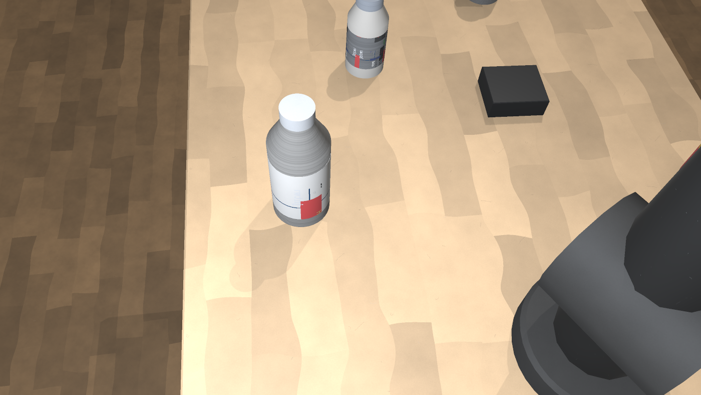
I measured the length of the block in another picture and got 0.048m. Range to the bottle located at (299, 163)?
0.505m.
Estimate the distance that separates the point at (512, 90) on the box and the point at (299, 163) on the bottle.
0.293m.
